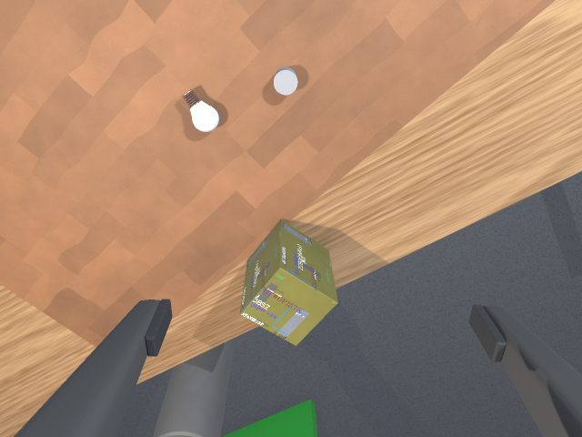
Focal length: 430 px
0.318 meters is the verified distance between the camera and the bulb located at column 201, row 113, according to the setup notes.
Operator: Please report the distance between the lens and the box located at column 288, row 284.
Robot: 0.315 meters.
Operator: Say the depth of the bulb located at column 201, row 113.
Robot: 0.318 meters.
